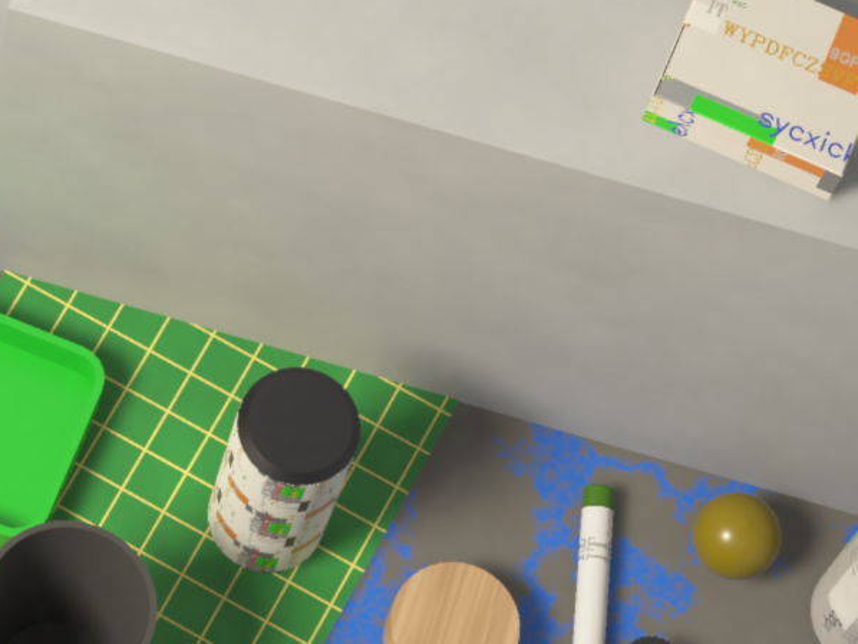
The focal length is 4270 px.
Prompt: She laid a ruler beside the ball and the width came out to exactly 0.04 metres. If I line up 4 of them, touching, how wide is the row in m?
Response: 0.16 metres

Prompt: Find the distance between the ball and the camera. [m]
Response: about 2 metres

